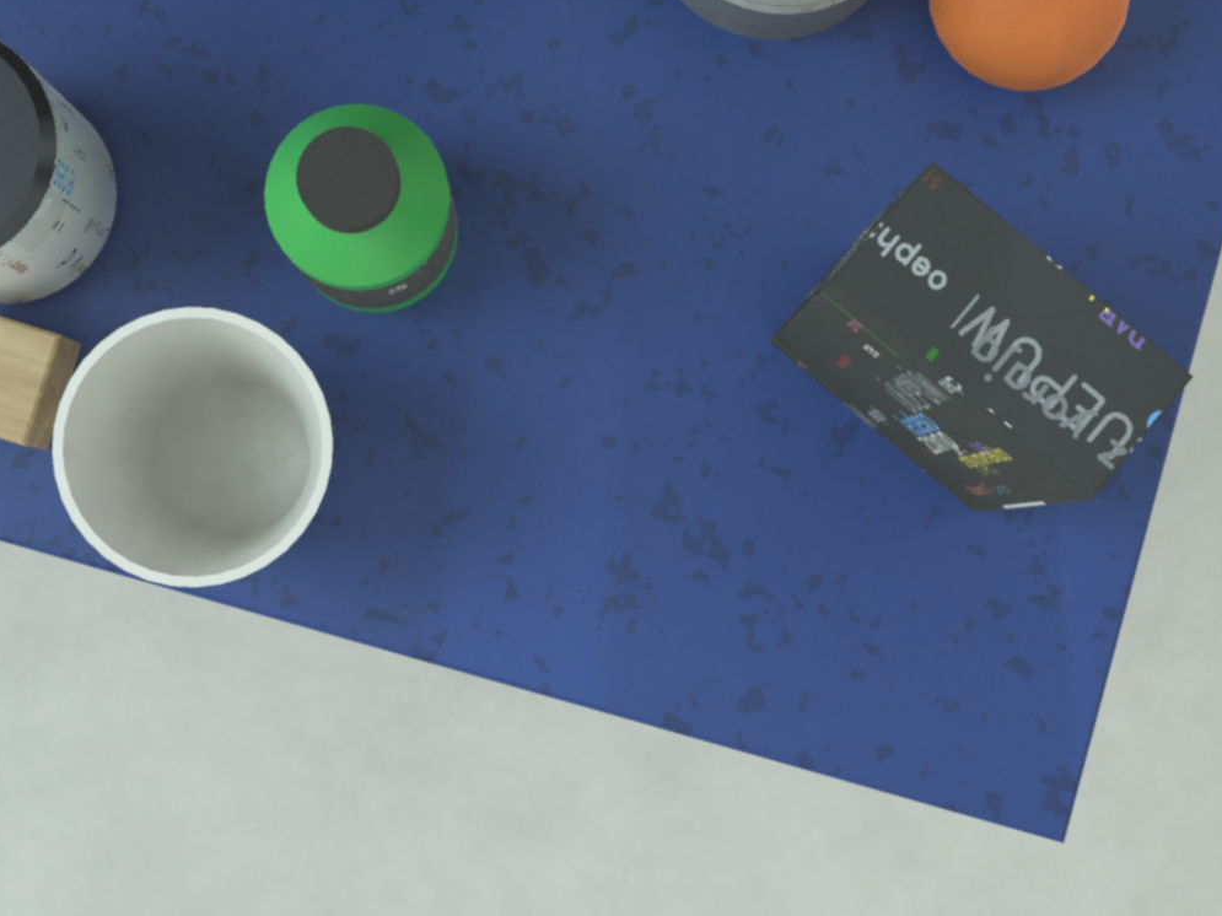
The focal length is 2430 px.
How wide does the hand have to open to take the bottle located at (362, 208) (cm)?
5.5cm
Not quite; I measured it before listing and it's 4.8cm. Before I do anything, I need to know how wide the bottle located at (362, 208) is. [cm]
4.8cm
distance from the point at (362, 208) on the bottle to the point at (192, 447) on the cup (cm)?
12.7cm
